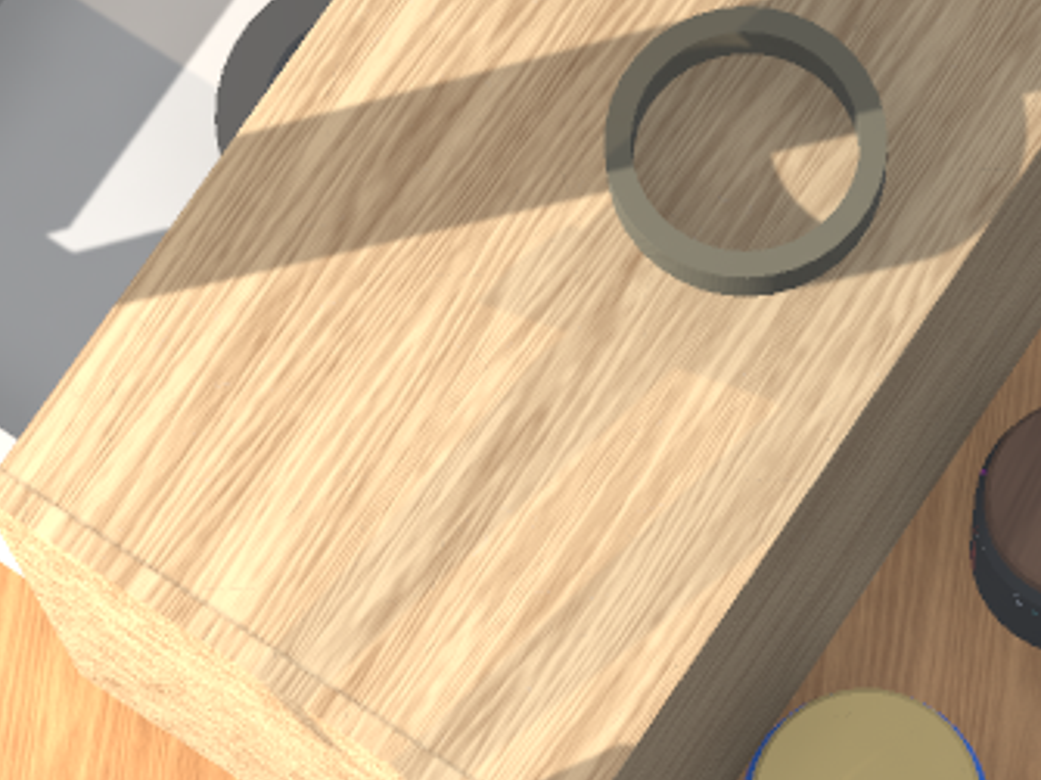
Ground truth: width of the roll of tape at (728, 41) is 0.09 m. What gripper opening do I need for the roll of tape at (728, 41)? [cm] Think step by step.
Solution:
Actual size ≈ 9.0 cm (your figure)
Answer: 9.0 cm
